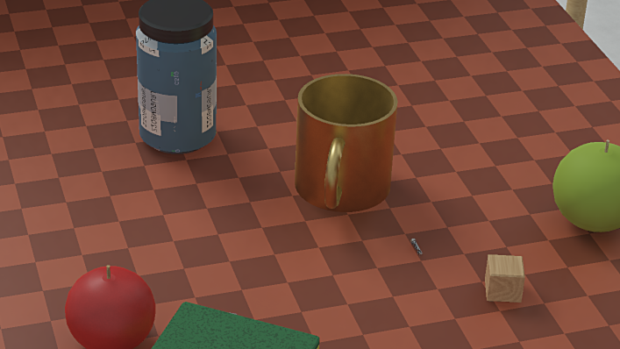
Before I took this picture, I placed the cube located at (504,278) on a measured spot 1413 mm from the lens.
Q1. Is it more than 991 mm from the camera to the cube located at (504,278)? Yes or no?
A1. yes

